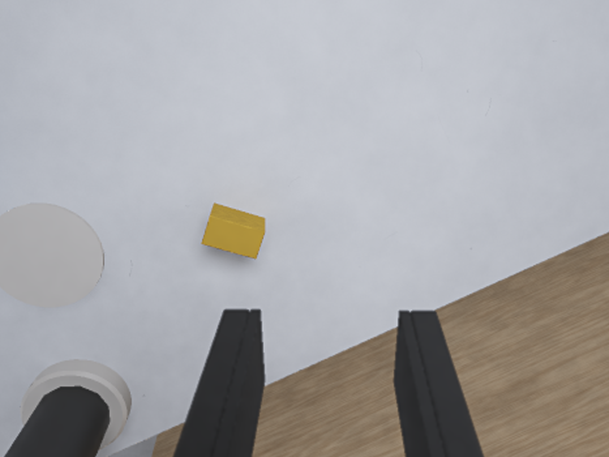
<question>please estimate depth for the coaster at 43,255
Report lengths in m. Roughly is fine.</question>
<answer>0.42 meters</answer>
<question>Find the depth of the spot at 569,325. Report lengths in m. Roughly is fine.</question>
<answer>0.86 meters</answer>
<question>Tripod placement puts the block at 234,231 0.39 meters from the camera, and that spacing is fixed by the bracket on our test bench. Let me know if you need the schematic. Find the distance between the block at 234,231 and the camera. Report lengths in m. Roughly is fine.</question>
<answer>0.39 meters</answer>
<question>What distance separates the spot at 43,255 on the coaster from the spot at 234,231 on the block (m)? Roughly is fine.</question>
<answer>0.16 meters</answer>
